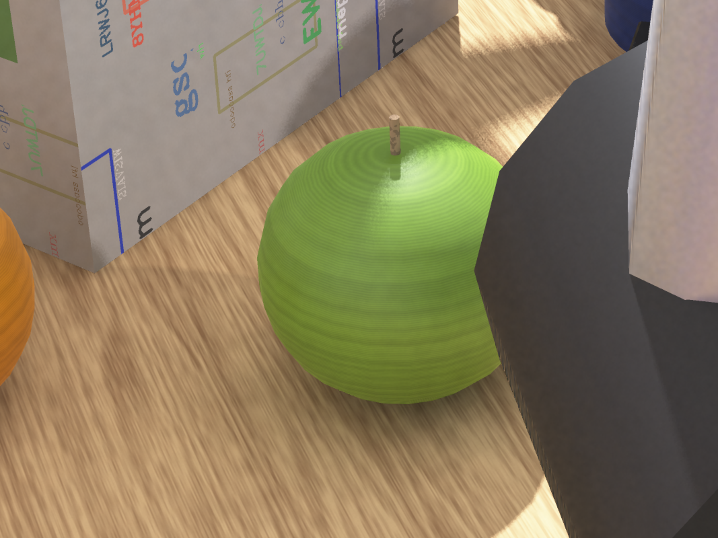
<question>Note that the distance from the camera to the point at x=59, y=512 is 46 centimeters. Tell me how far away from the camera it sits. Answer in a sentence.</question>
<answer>The answer is 46 centimeters.</answer>
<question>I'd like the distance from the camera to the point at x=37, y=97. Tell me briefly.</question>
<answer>50.8 centimeters.</answer>
